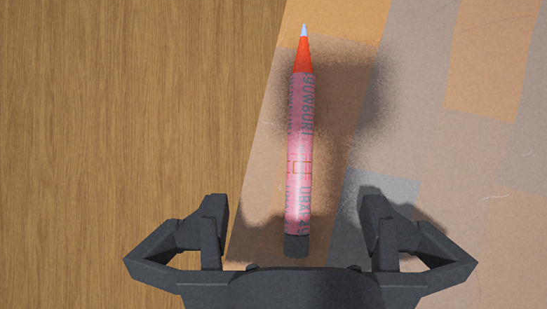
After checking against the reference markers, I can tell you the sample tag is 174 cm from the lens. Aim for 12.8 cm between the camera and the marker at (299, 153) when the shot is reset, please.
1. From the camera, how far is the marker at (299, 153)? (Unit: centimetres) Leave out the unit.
17.1
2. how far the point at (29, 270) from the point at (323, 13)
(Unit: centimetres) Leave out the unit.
123.9
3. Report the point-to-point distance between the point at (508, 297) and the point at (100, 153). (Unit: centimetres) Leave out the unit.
106.7
